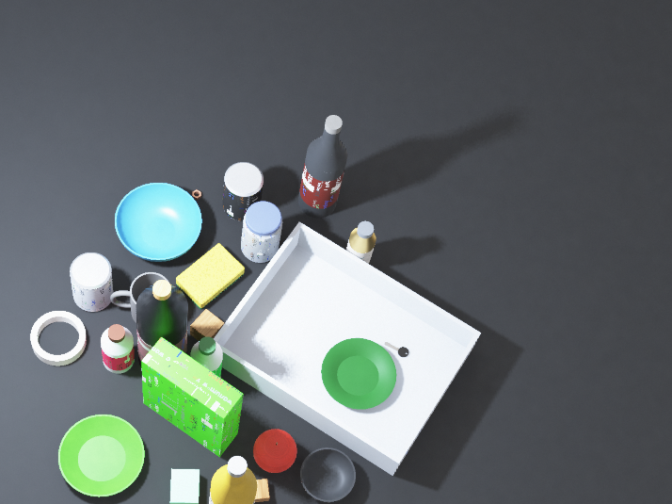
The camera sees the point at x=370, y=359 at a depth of 260 cm.
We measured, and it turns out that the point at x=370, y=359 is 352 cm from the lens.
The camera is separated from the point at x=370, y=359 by 352 cm.
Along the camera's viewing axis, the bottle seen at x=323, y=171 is 346 cm out.
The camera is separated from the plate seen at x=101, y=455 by 334 cm.
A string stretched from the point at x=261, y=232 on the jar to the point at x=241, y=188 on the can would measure 14 cm.
